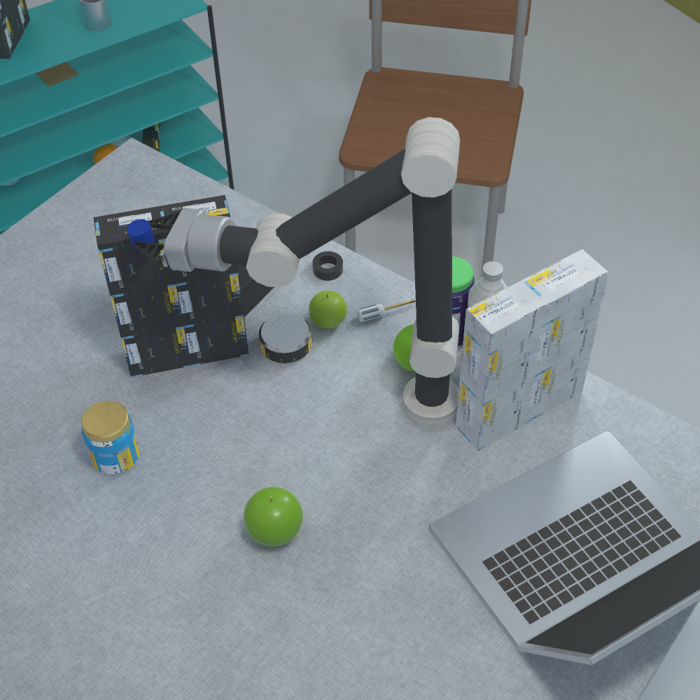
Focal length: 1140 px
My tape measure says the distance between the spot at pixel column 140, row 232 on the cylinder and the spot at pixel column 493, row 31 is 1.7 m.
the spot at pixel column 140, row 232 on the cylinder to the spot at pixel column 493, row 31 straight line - 1.7 m
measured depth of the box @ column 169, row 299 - 1.7 m
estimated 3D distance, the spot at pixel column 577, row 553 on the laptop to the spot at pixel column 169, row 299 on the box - 0.69 m
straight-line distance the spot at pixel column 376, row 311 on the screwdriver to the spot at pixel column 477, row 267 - 1.44 m
